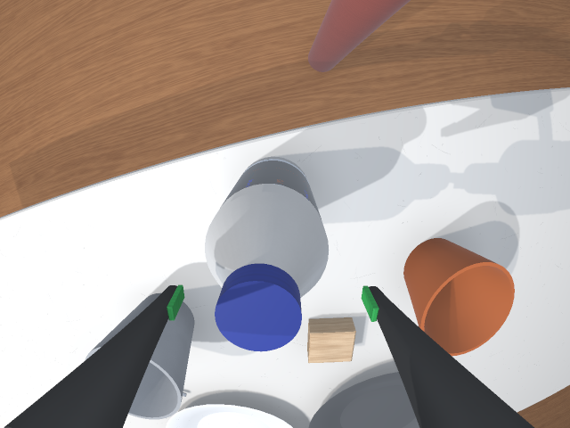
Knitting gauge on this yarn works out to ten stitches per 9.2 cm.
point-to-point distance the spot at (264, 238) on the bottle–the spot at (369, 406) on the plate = 34.7 cm
